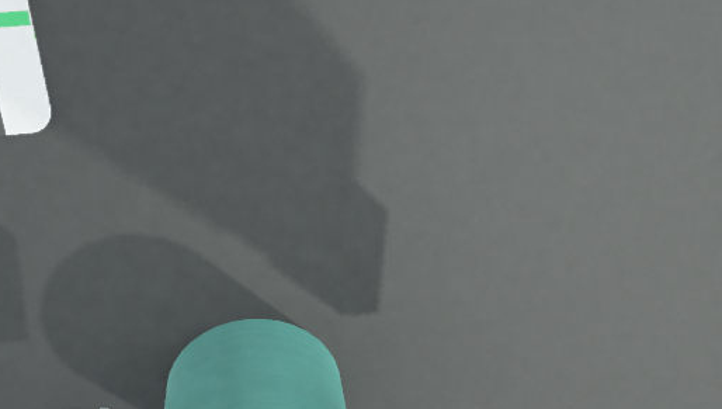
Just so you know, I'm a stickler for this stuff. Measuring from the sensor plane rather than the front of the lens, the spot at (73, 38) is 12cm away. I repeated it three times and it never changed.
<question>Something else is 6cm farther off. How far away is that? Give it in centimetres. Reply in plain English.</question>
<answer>Going by the figure you gave, it's 18cm.</answer>
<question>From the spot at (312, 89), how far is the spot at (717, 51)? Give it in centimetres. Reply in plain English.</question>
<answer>I get 6cm.</answer>
